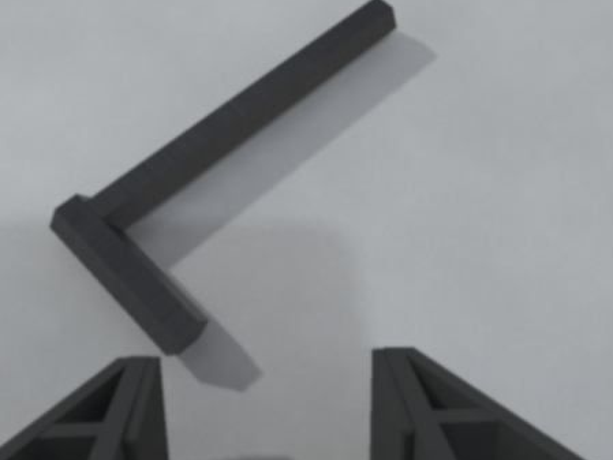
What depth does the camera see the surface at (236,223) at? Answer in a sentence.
The surface at (236,223) is at a depth of 111 millimetres.

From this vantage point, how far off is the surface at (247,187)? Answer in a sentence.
The distance between the lens and the surface at (247,187) is 114 millimetres.

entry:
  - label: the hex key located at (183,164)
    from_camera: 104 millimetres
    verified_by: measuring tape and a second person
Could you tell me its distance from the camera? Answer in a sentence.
The hex key located at (183,164) sits 104 millimetres from the camera.

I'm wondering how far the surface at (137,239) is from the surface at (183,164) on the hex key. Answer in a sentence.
The direct distance between the surface at (183,164) on the hex key and the surface at (137,239) works out to 14 millimetres.

